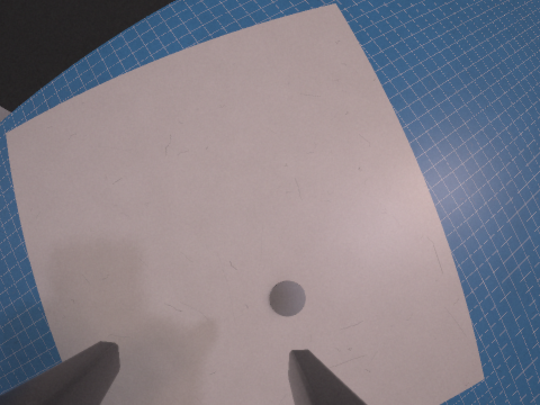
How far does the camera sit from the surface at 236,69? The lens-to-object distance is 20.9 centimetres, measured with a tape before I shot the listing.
20.9 centimetres.
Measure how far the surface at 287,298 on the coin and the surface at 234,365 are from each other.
4.8 centimetres.
